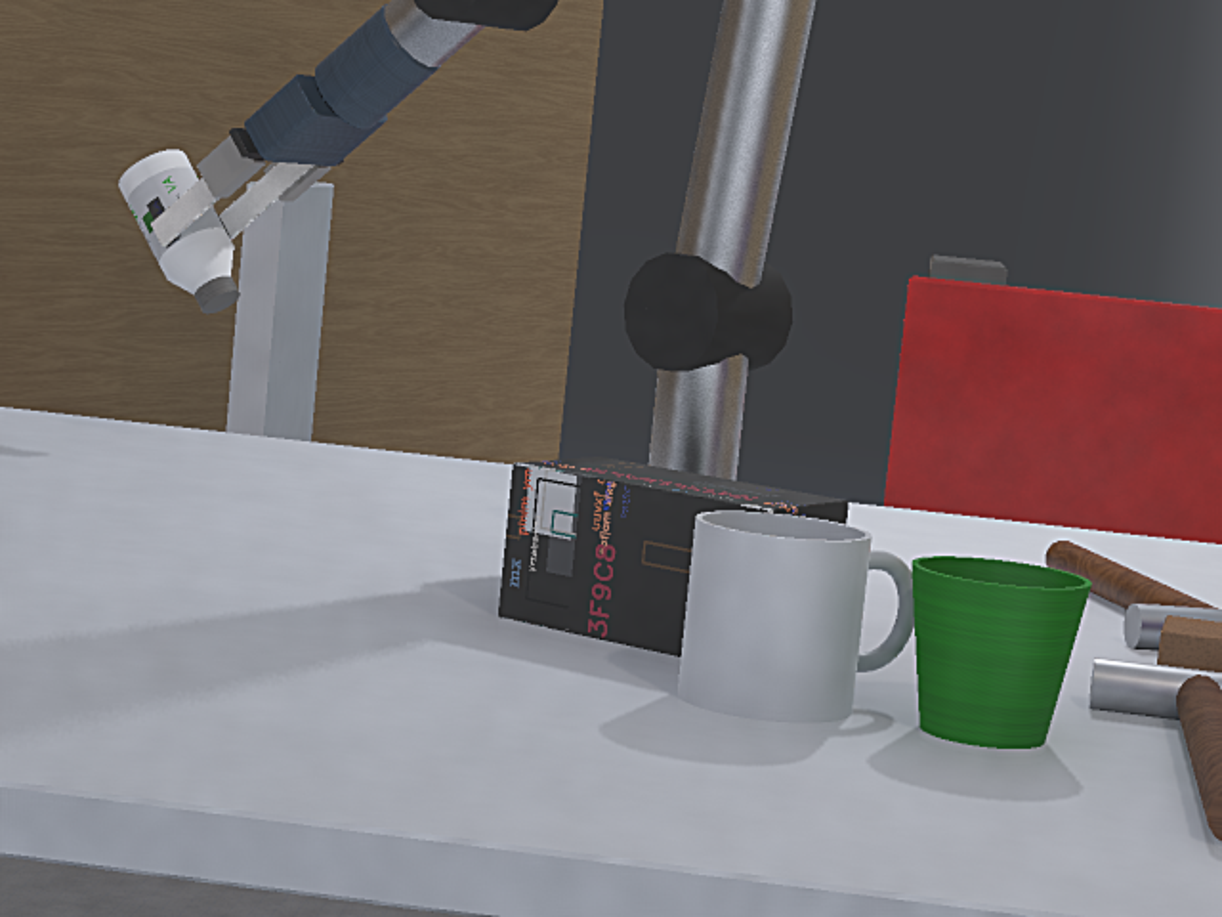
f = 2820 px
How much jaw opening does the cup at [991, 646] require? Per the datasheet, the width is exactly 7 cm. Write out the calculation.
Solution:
True size ≈ 7.0 cm, as given
Answer: 7.0 cm
